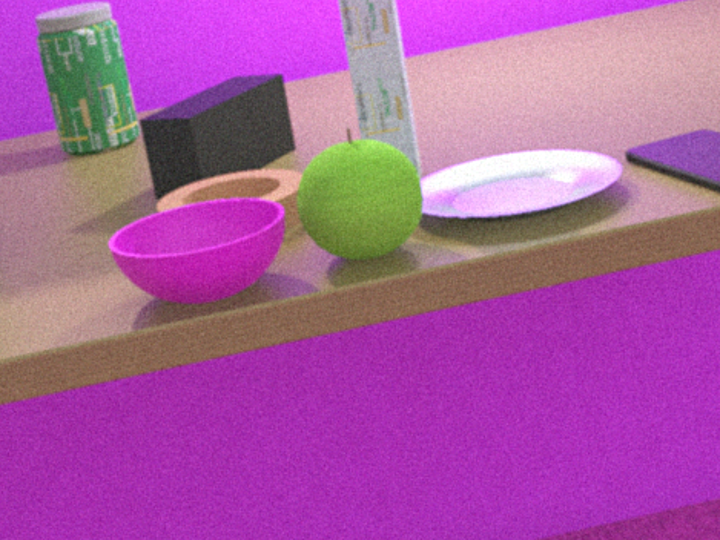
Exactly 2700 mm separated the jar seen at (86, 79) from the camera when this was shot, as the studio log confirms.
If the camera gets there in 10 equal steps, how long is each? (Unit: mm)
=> 270 mm
